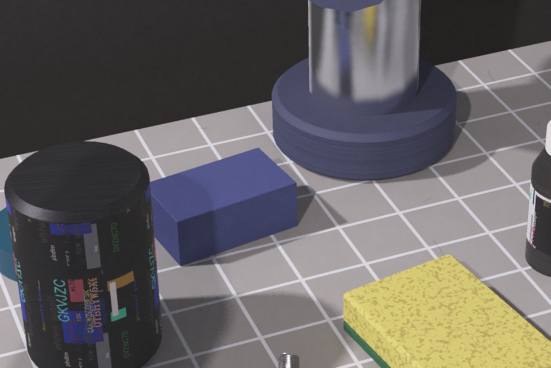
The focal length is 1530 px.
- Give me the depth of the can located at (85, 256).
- 76.5 centimeters
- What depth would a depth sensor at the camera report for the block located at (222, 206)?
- 89.5 centimeters
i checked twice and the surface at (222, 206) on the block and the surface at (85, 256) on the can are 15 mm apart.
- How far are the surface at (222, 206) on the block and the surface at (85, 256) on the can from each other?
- It looks closer to 14.7 centimeters, so I'd double-check that 15 mm.
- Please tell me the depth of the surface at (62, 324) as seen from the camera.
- 78.9 centimeters
